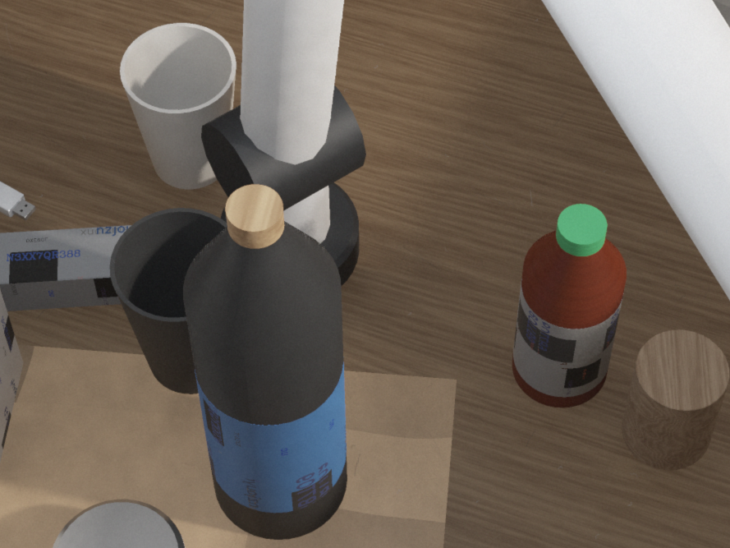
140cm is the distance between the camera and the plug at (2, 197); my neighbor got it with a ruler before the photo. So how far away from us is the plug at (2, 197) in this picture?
140cm
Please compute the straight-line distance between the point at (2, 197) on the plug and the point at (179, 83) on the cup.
15.7cm
